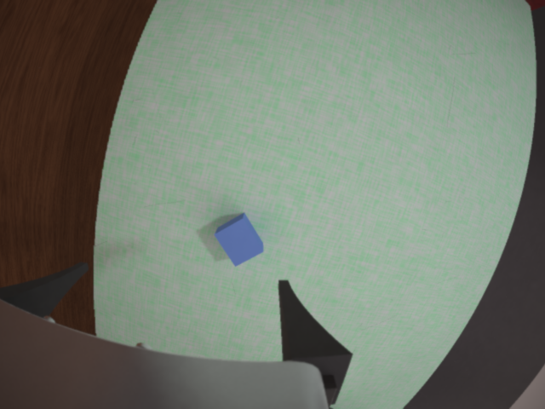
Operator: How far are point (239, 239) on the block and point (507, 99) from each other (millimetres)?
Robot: 378 mm
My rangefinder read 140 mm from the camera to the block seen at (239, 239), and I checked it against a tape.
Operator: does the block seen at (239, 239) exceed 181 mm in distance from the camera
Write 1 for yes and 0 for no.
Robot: 0
